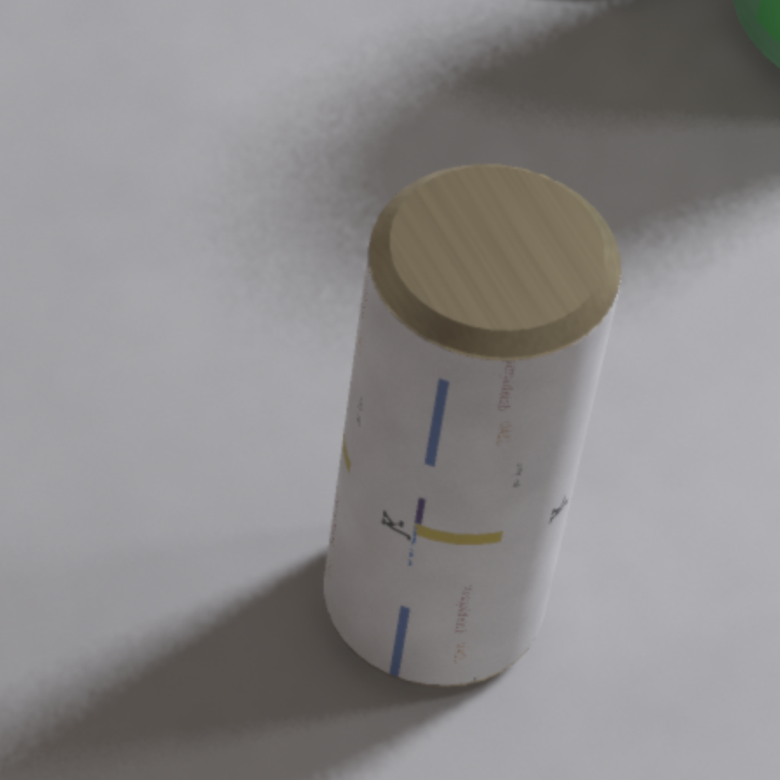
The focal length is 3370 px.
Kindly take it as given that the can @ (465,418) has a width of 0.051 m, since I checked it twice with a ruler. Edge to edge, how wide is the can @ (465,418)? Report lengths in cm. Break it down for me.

Real size ≈ 5.1 cm (given)
There's nothing to calculate: the width is 5.1 cm.
